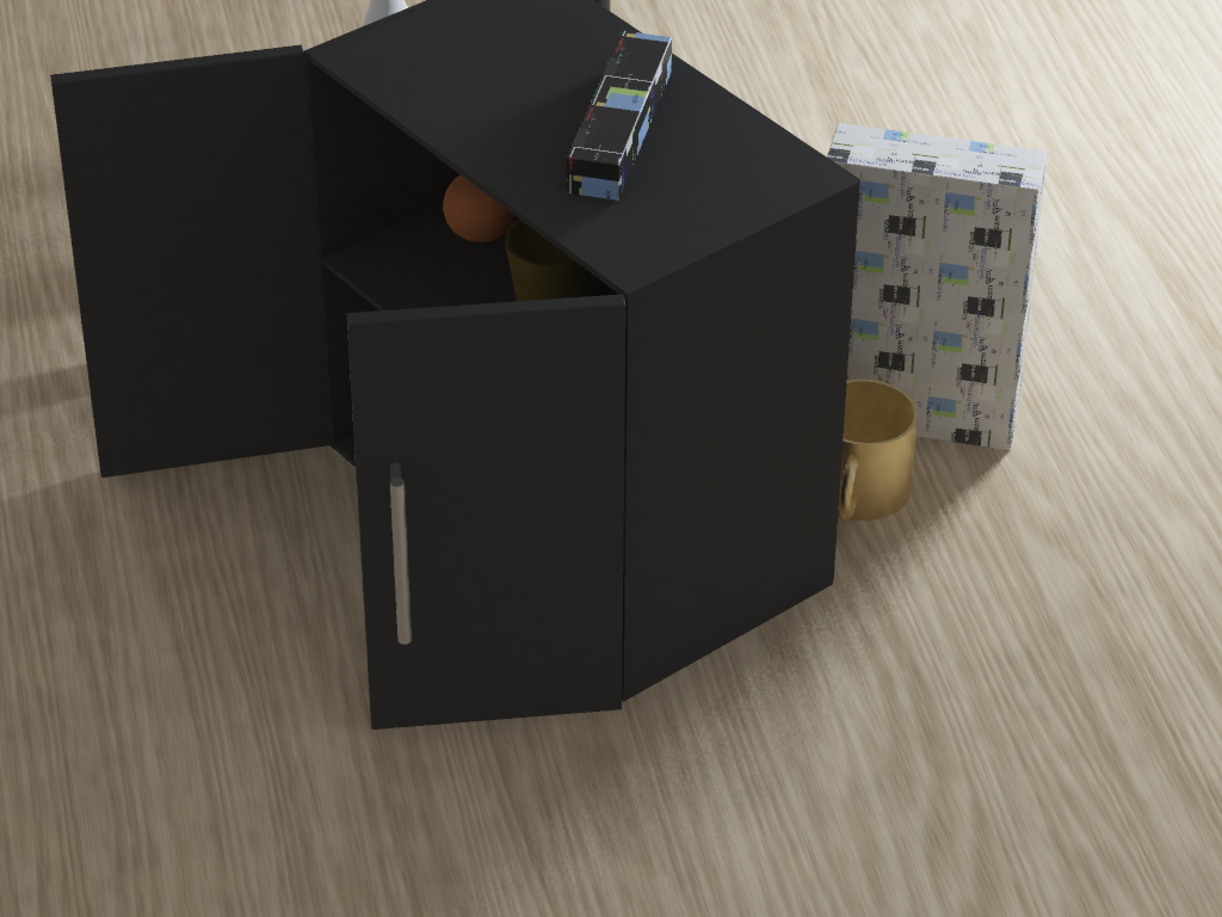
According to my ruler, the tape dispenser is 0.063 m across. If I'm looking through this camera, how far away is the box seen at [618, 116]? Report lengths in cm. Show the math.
Physical span: about 4.9 cm
Edges: (589, 103), (648, 127)
Span in pixels = sqrt((648 - 589)^2 + (127 - 103)^2) = 64 px
Focal length: about 3260 px
Depth = focal length * physical span / span in pixels = 3260 * 4.9 / 64 = 249.6 cm
